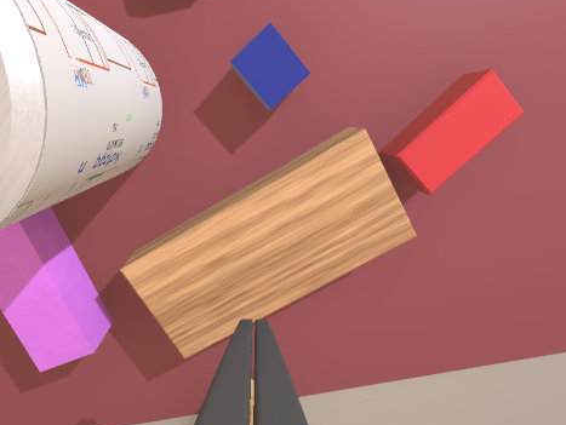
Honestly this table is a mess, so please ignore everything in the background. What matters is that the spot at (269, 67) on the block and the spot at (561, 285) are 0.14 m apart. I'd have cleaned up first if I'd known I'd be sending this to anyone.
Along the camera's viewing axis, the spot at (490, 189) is 0.155 m out.
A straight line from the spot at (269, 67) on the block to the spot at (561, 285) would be 0.14 m long.
